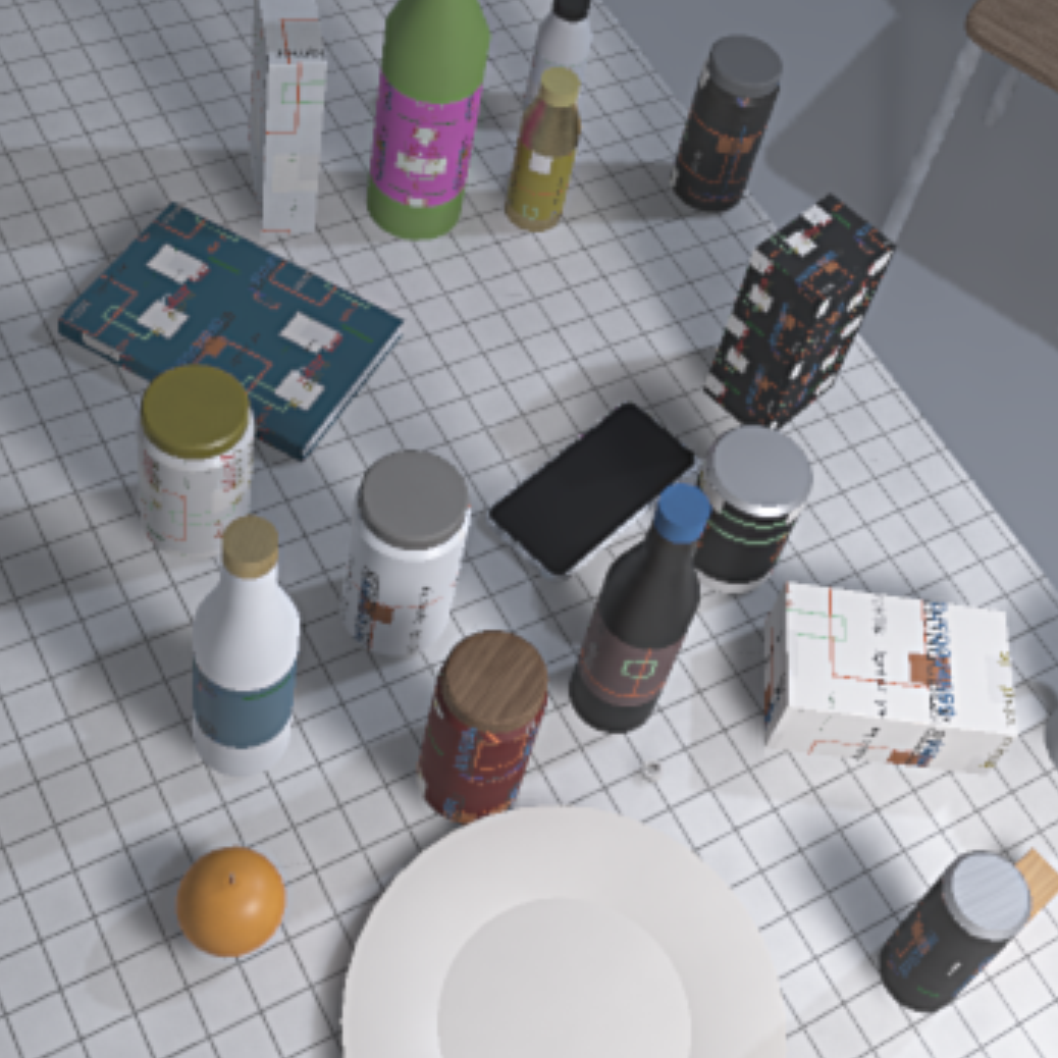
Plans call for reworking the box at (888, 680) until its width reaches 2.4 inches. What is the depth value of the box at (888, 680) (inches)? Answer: The camera is separated from the box at (888, 680) by 46.5 inches.
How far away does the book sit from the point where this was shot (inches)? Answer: The distance between the lens and the book is 51.5 inches.
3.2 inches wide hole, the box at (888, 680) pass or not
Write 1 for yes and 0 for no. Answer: 0
